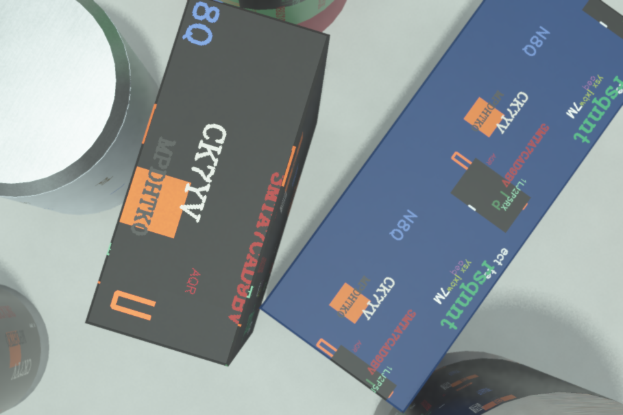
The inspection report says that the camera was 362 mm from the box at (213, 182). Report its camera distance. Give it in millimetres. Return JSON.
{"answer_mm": 362}

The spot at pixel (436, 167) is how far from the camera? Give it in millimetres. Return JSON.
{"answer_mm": 464}

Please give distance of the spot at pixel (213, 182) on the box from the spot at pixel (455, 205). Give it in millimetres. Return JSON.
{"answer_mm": 141}

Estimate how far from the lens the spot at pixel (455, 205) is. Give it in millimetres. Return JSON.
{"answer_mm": 463}

